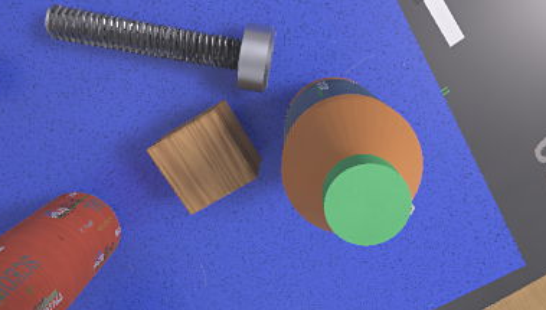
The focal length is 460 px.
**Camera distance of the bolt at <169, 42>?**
26.1 centimetres

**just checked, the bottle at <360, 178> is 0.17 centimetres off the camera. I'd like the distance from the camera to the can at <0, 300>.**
19.7 centimetres

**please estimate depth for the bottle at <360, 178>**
It looks closer to 15.3 centimetres, so I'd double-check that 0.17 centimetres.

